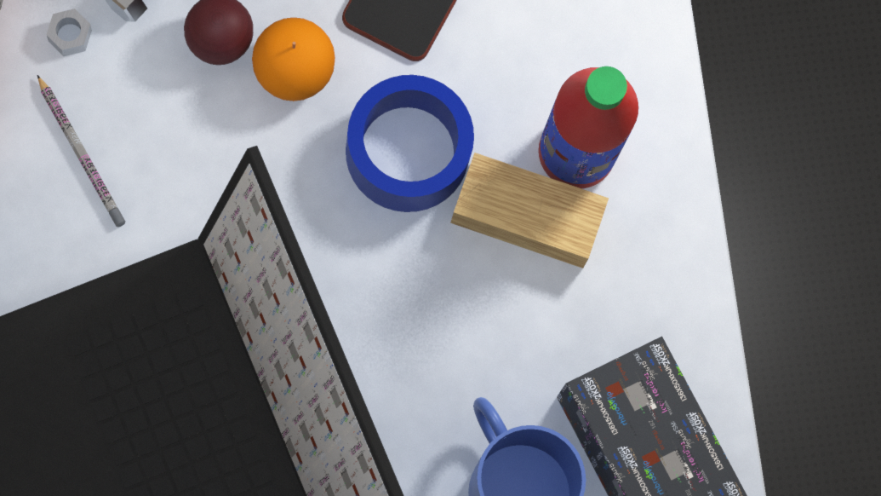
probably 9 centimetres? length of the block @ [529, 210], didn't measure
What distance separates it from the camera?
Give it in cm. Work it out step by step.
True span: about 11.3 cm
Edges: (462, 187), (596, 233)
Span in the image = sqrt((596 - 462)^2 + (233 - 187)^2) = 142 px
Focal length: about 2390 px
Distance from the camera = focal length * true span / span in the image = 2390 * 11.3 / 142 = 190.2 cm
